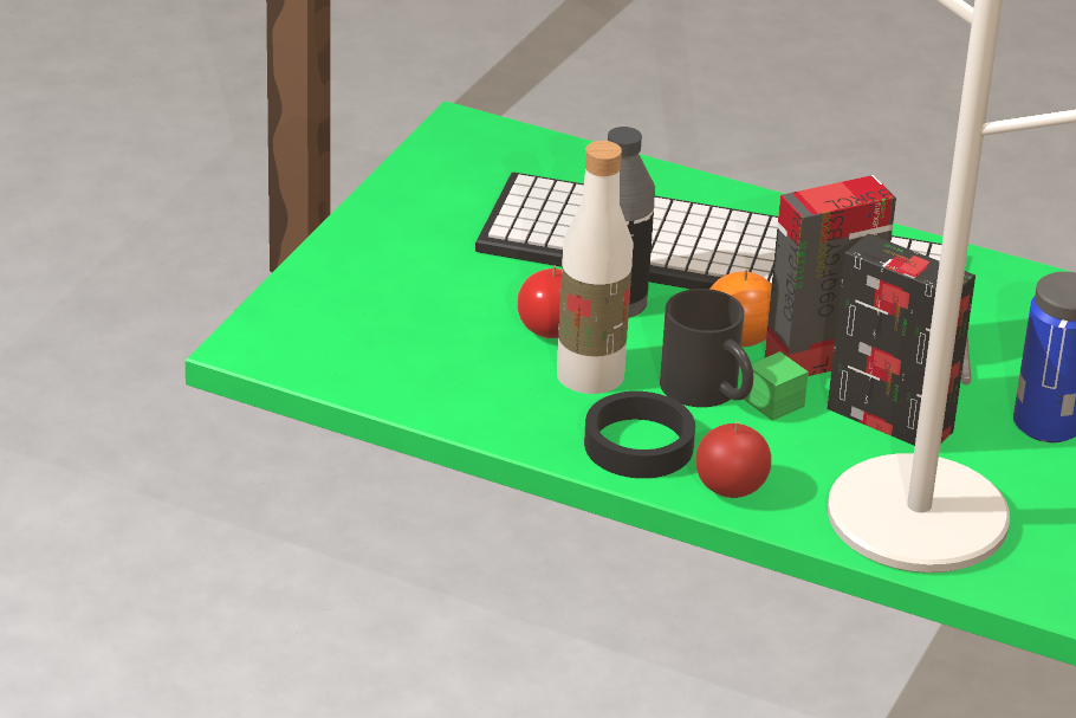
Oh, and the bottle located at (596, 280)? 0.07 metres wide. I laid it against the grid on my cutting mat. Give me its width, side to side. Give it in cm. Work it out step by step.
Actual size ≈ 7.0 cm (as stated)
So the width is 7.0 cm.
